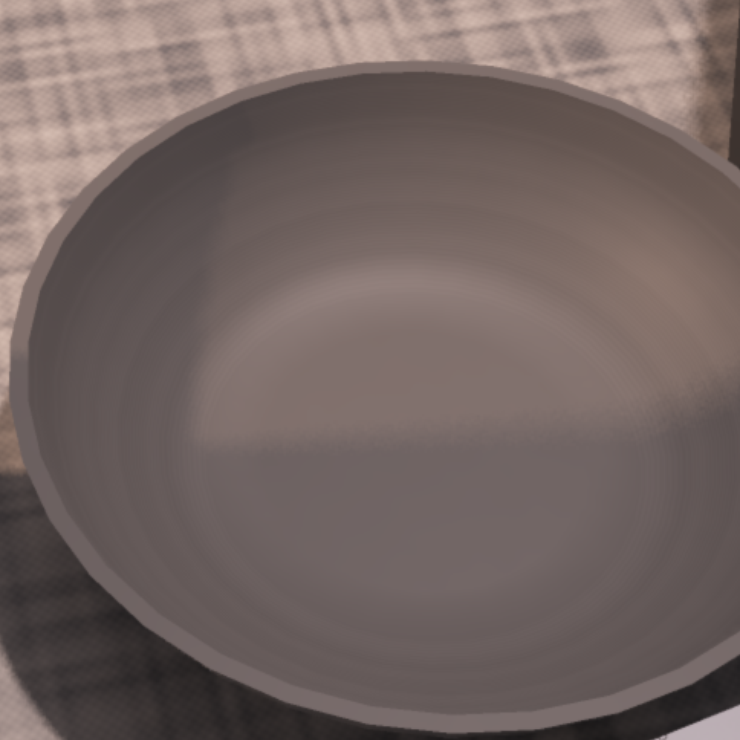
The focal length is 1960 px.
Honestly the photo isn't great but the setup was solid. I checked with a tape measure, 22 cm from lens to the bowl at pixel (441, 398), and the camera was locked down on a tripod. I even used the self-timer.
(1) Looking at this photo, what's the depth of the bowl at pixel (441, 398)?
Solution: 22 cm
